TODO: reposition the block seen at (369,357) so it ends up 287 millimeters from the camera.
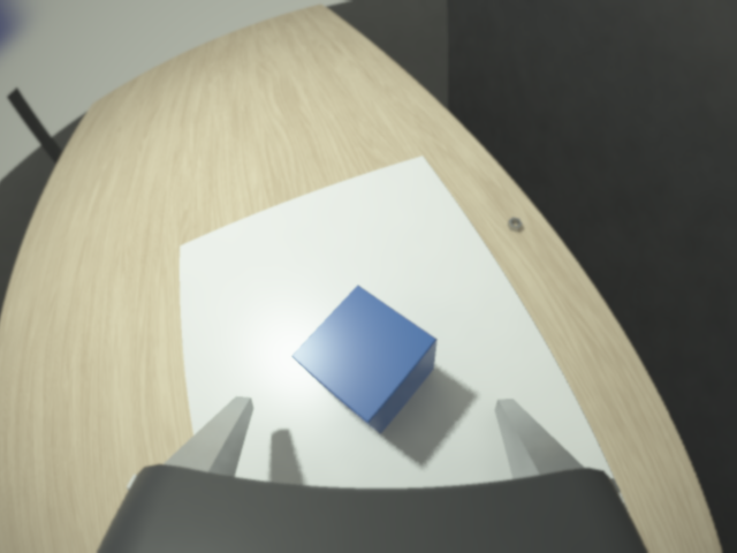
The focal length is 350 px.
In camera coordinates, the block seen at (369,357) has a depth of 109 millimeters.
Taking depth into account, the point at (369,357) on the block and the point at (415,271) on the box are 65 millimeters apart.
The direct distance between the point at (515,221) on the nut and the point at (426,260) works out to 118 millimeters.
